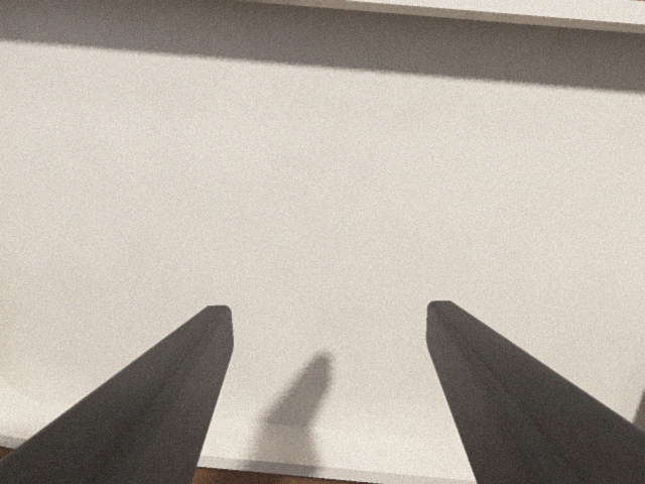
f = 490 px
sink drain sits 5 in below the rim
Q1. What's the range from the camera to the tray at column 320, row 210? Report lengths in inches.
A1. roughly 7 in

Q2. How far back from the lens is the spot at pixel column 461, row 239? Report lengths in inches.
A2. roughly 7 in

